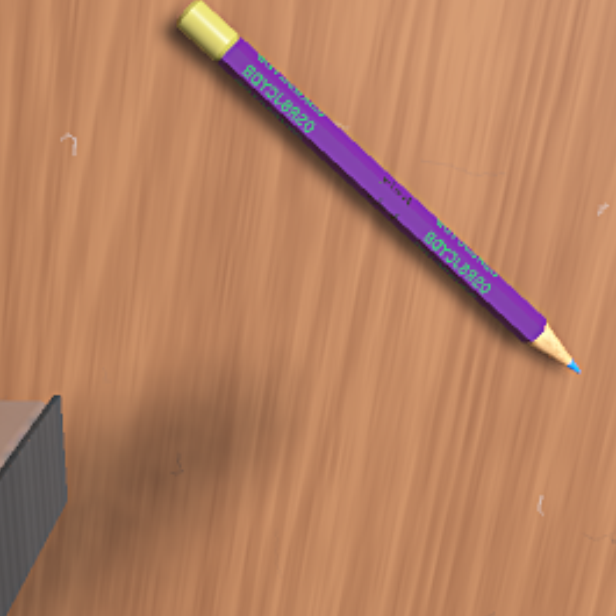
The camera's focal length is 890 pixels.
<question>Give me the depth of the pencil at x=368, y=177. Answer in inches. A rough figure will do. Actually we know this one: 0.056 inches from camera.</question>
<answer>0.056 inches can't be right. It looks like about 8 inches.</answer>
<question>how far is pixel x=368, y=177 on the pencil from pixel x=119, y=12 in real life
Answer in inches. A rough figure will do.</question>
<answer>3 inches</answer>
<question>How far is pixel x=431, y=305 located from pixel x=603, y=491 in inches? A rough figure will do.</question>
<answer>3 inches</answer>
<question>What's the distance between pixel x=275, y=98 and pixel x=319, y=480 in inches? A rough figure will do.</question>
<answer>4 inches</answer>
